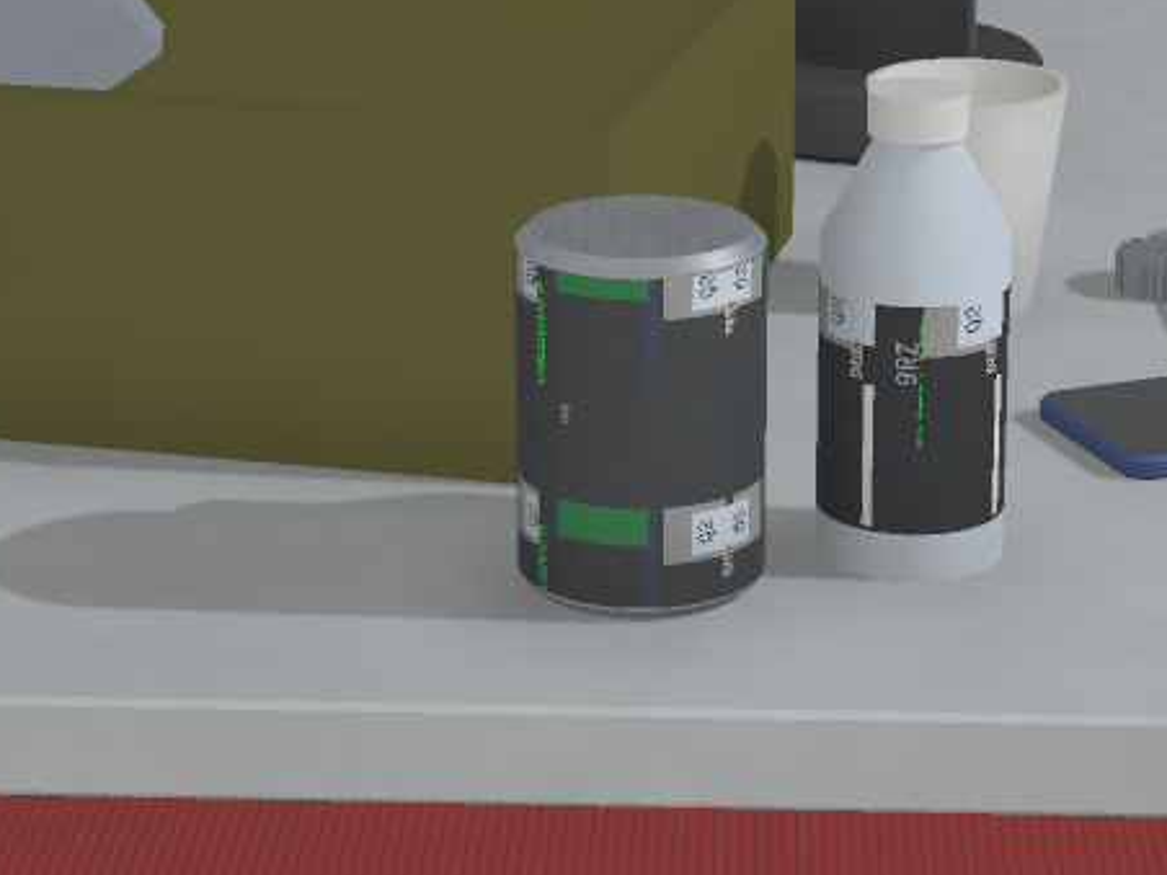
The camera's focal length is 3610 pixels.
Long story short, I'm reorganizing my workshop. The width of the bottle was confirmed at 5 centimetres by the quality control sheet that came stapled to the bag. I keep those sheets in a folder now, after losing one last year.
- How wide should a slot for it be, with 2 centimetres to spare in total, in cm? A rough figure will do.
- 7 centimetres
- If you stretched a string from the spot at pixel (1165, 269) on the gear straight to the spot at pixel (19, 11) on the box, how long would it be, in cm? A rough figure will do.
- 40 centimetres
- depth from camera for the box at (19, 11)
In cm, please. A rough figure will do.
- 125 centimetres
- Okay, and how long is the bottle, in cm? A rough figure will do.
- 13 centimetres
